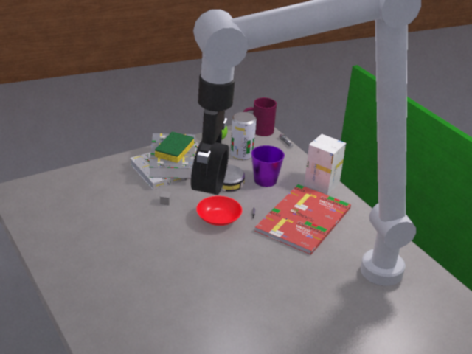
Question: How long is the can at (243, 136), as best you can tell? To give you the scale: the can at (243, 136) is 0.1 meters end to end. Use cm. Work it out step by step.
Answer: True size ≈ 10.0 cm (given)
No estimate is needed, so the answer is 10.0 cm.
